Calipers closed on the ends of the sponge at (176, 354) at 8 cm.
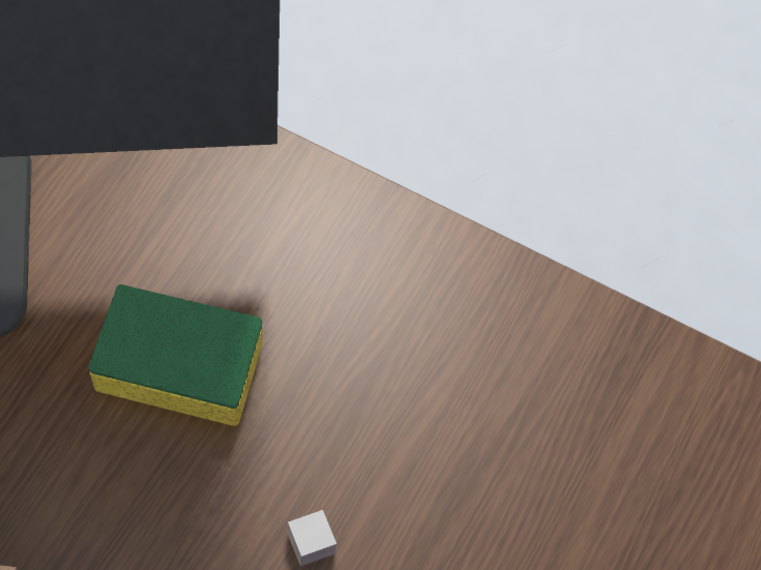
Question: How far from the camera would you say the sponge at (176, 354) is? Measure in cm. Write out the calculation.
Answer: Real size ≈ 8.0 cm (given)
Edge pixels: (99, 334), (253, 373)
Size in the image = √((253 − 99)² + (373 − 334)²) = 159 px
Focal length ≈ 1330 px
Depth = focal length × real size / size in the image = 1330 × 8.0 / 159 = 66.9 cm
